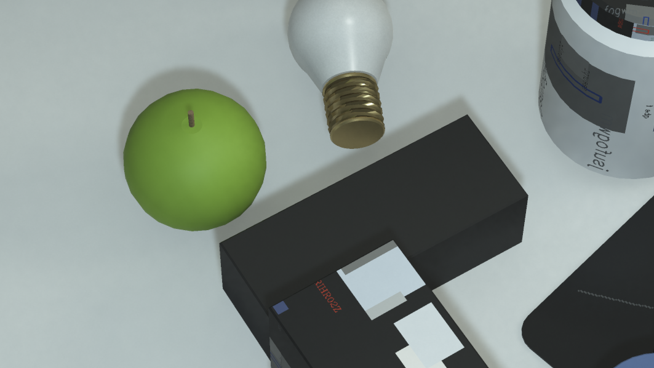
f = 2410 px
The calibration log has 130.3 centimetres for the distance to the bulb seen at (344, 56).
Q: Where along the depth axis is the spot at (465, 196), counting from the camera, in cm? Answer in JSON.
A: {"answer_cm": 125.4}
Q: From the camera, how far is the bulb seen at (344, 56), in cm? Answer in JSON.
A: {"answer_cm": 130.3}
